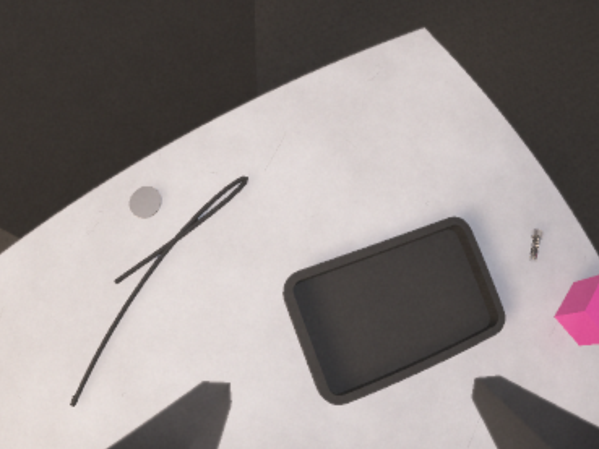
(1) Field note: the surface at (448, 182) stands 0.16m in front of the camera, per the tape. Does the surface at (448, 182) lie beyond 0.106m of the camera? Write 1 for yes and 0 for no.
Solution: 1
